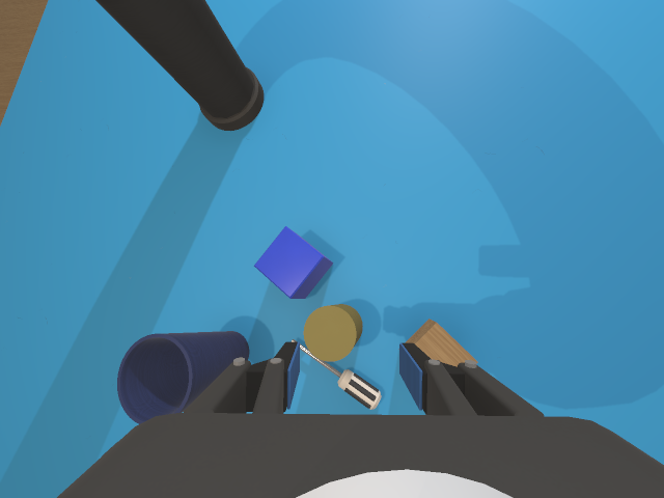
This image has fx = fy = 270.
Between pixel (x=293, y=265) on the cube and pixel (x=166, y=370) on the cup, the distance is 6.3 in.
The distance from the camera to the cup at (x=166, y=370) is 10.4 in.
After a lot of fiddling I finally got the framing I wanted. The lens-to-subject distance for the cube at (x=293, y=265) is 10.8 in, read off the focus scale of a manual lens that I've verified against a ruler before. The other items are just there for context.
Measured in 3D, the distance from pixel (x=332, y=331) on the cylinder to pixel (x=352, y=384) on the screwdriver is 2.9 in.
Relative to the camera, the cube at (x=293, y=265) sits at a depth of 10.8 in.
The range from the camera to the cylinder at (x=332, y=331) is 9.5 in.
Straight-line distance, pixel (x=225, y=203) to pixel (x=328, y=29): 11.2 in.
